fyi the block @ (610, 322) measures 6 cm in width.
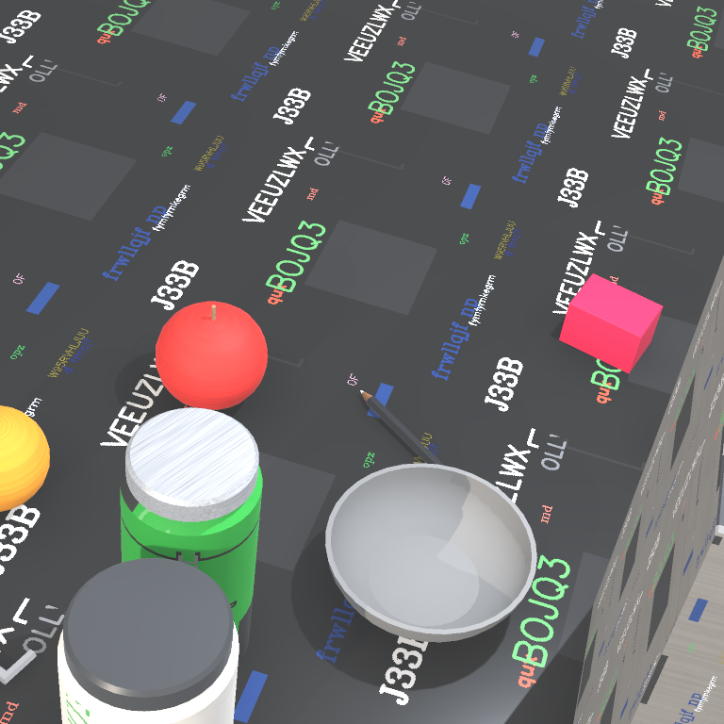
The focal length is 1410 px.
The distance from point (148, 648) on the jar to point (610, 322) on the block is 42 cm.
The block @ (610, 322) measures 6 cm across.
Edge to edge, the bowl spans 11 cm.
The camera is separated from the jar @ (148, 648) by 59 cm.
